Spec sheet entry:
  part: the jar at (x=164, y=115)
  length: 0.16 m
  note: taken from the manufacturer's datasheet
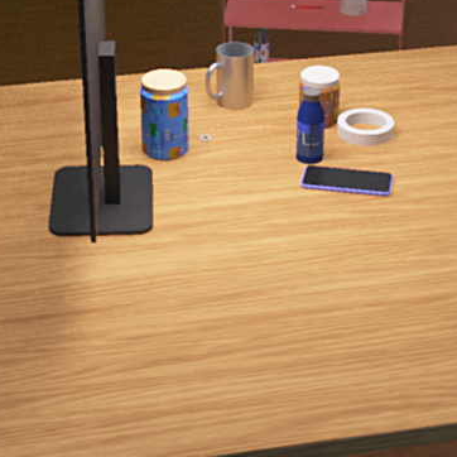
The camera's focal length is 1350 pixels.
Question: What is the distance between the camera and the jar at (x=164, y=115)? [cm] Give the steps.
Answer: Actual size = 16.0 cm (from the question)
Endpoints: (163, 70), (165, 159)
Size in pixels = √((165 − 163)² + (159 − 70)²) = 89 px
Distance from the camera = focal length × actual size ÷ size in pixels = 1350 × 16.0 ÷ 89 = 242.7 cm
